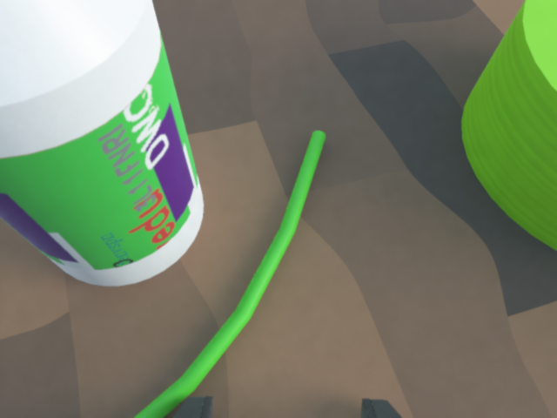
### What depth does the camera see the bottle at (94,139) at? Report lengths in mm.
roughly 80 millimetres

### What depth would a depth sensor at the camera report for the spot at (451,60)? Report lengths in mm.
roughly 193 millimetres

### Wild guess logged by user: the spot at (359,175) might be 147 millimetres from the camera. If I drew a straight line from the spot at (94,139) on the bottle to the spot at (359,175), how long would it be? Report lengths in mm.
roughly 104 millimetres

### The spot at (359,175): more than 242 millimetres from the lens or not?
no

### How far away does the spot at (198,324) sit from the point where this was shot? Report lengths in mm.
roughly 130 millimetres

